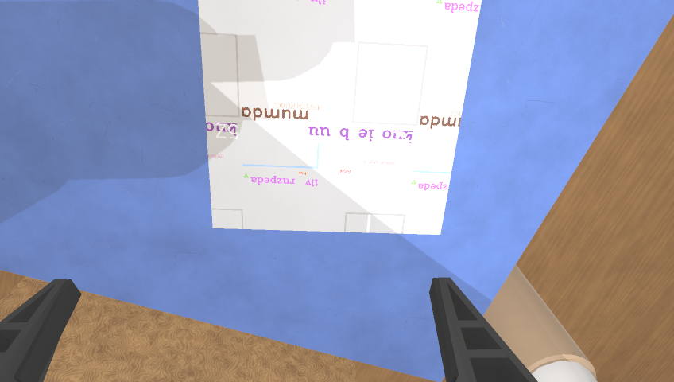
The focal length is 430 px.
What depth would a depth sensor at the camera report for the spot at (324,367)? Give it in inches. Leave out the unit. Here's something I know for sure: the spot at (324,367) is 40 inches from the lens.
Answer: 40
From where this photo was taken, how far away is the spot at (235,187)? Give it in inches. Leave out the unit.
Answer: 19.8
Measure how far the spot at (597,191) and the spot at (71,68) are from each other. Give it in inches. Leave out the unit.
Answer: 63.5
